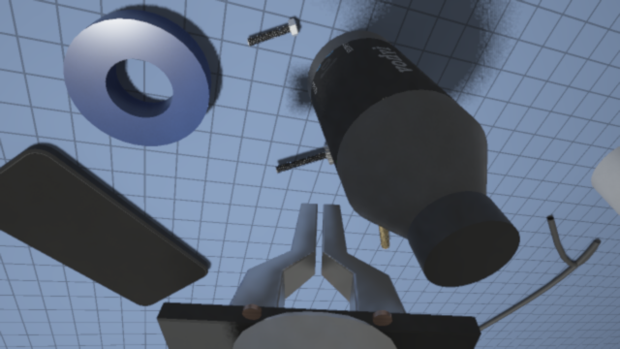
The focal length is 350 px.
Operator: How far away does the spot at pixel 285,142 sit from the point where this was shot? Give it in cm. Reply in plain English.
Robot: 23.5 cm, roughly.
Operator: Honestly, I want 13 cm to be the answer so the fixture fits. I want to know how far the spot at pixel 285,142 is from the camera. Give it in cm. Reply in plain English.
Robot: Roughly 23.5 cm from the viewpoint.
